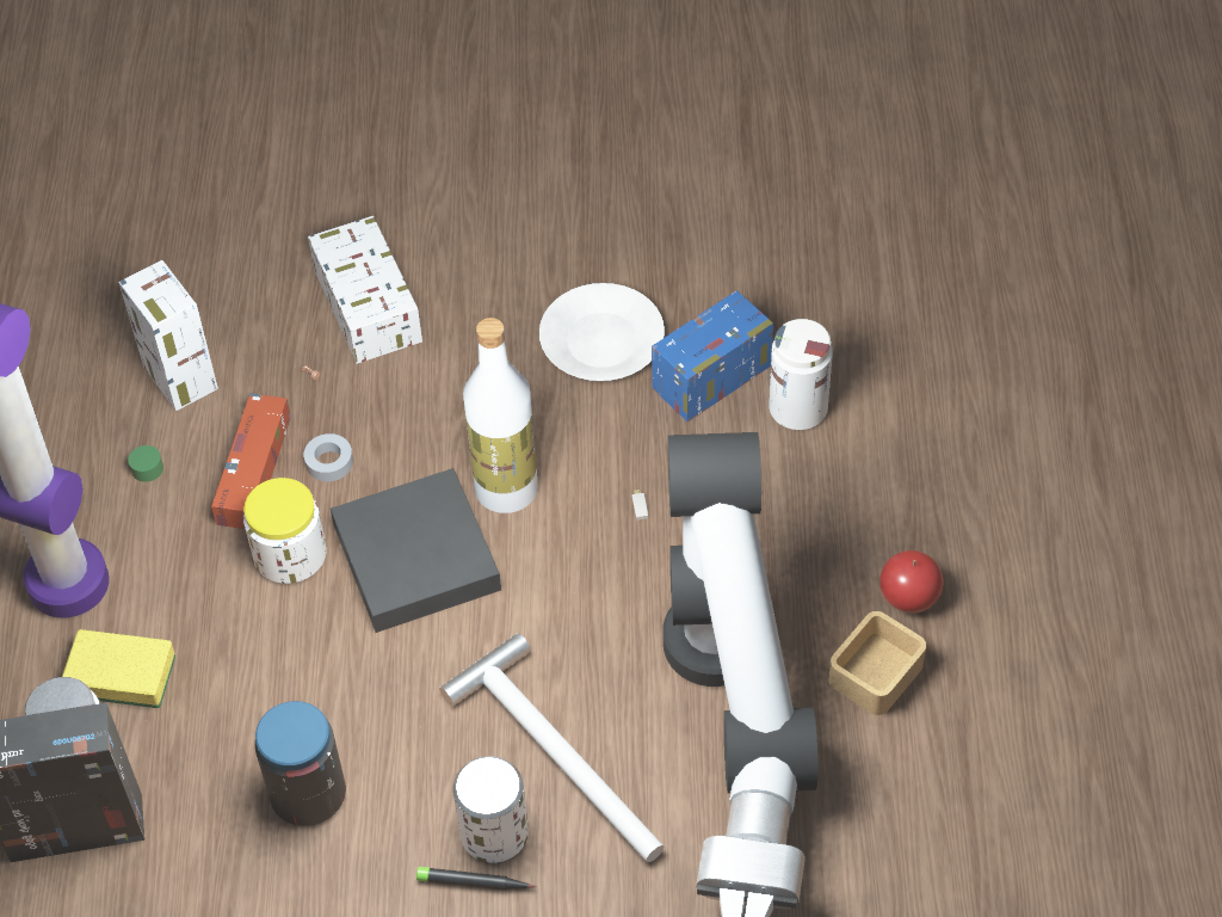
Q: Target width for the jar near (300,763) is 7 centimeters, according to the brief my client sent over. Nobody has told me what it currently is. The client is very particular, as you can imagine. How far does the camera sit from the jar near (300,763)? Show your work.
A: Actual span ~ 8.2 cm
Edges: (262, 772), (338, 753)
Span in the image = sqrt((338 - 262)**2 + (772 - 753)**2) = 78 px
Focal length ~ 2410 px
Distance from the camera = focal length * actual span / span in the image = 2410 * 8.2 / 78 = 253.4 cm
